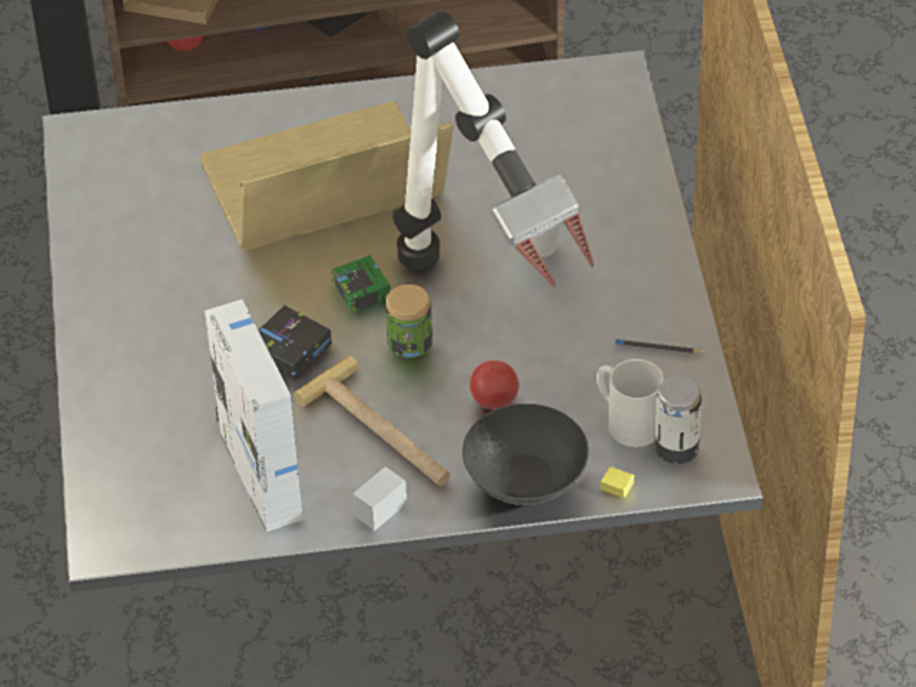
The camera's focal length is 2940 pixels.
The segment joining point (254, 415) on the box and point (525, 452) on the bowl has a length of 0.49 m.
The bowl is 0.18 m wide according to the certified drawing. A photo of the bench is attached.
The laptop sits 4.49 m from the camera.
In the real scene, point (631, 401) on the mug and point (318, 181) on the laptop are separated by 0.62 m, point to point.
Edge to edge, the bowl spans 0.18 m.
